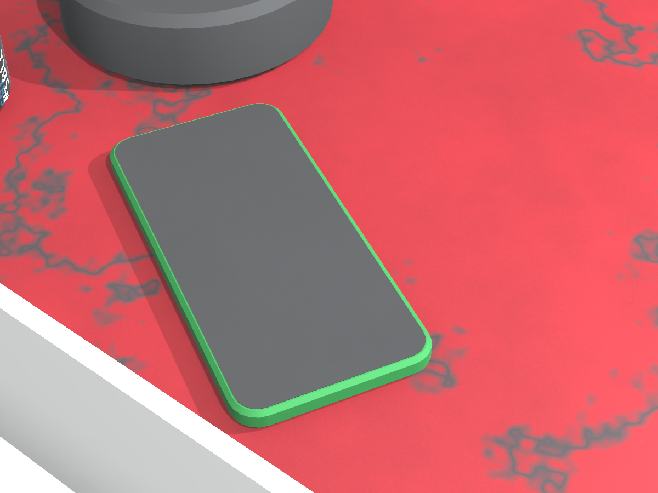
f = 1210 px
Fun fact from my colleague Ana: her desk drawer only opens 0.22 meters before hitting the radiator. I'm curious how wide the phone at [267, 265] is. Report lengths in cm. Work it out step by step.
Distance from the camera ≈ 41.3 cm
Edges: (176, 301), (351, 217)
Size in pixels = √((351 - 176)² + (301 - 217)²) = 194 px
Actual size = distance from the camera × size in pixels / focal length = 41.3 × 194 / 1210 = 6.6 cm
